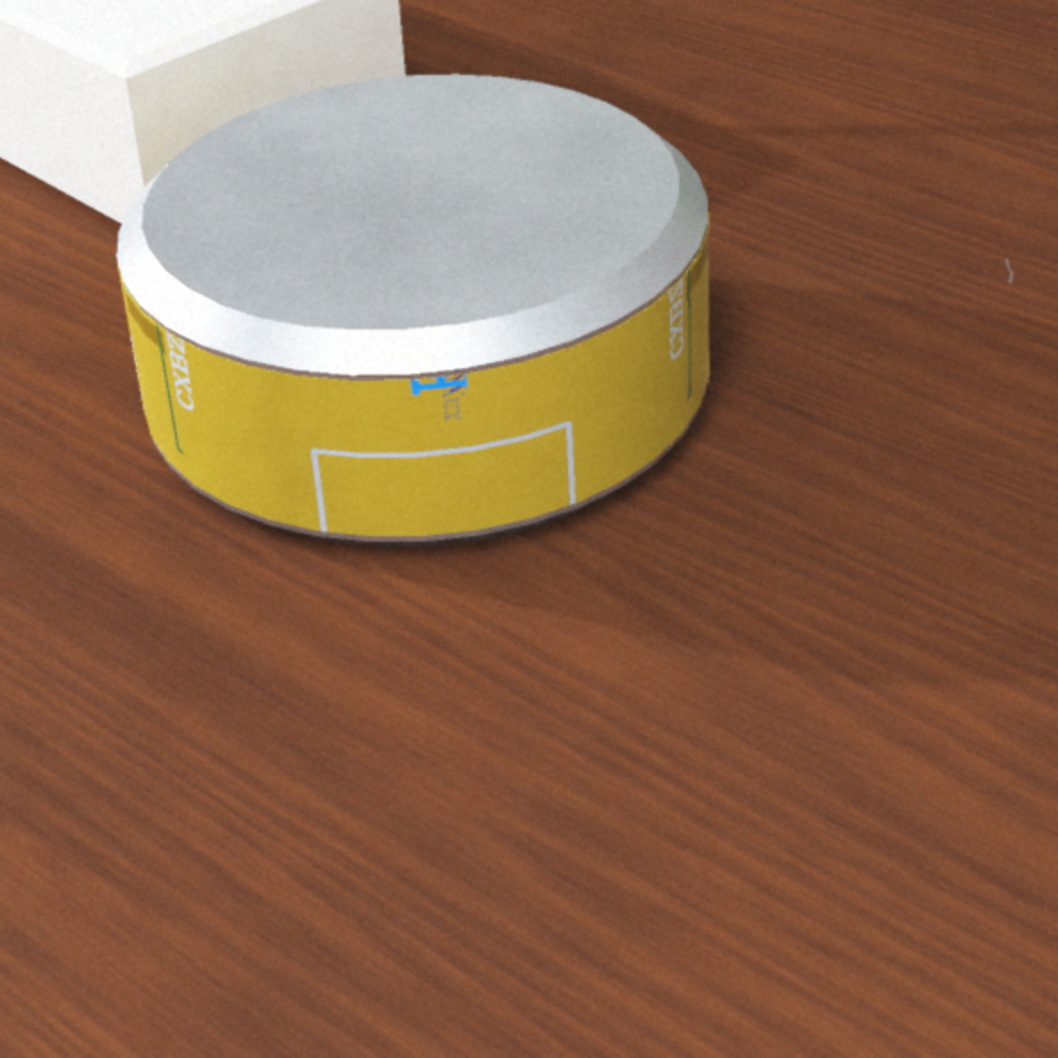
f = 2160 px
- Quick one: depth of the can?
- 11 in.
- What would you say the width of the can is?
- 3 in.
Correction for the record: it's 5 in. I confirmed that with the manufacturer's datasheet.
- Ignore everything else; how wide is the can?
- 5 in.
